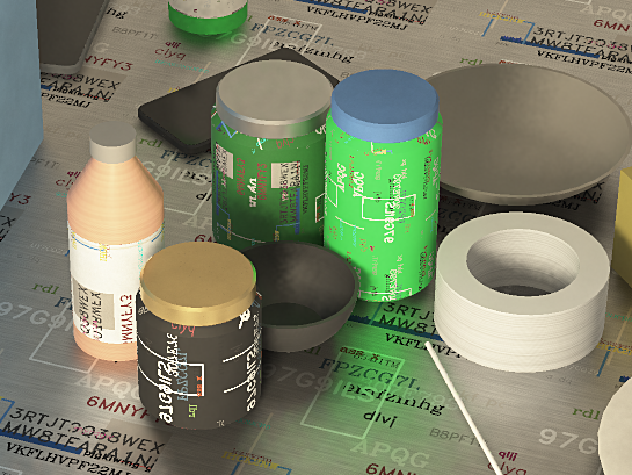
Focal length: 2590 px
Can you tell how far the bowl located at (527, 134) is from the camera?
About 1.94m.

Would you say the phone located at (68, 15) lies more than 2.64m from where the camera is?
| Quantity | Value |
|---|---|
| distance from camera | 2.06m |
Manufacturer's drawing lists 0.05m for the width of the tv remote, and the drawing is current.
Nope.

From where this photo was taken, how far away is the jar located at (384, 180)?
About 1.71m.

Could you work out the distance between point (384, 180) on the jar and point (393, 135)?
About 0.03m.

